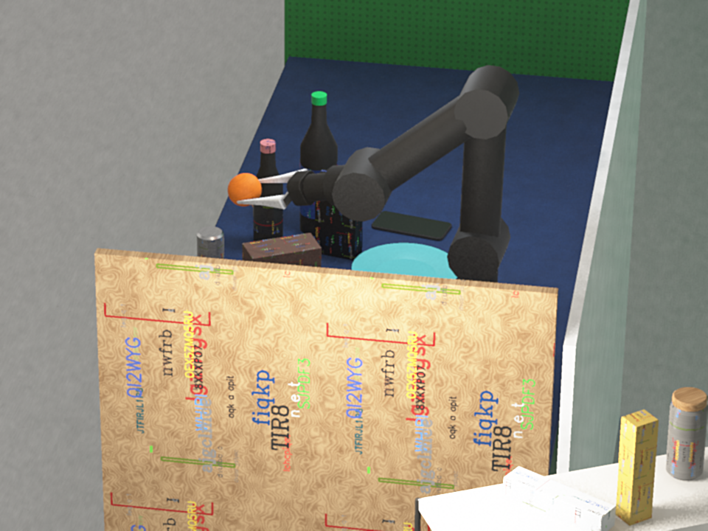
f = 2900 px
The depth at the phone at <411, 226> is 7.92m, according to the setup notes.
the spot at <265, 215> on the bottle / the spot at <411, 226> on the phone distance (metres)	0.43
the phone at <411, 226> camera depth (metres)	7.92
